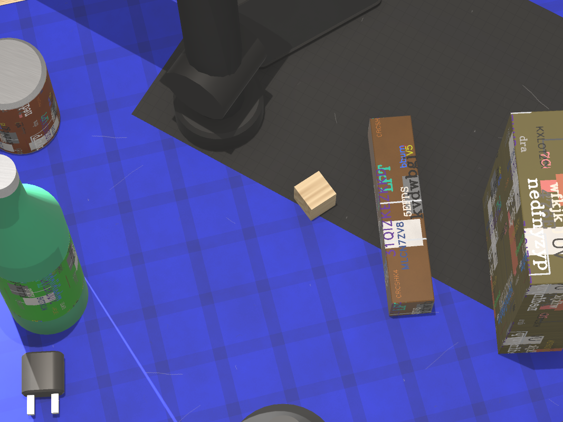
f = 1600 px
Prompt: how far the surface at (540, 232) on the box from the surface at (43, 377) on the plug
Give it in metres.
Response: 0.47 meters

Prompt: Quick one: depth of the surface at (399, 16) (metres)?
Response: 1.62 meters

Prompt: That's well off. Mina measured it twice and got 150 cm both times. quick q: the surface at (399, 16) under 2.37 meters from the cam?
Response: Yes

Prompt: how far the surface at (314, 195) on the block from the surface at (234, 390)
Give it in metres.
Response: 0.18 meters

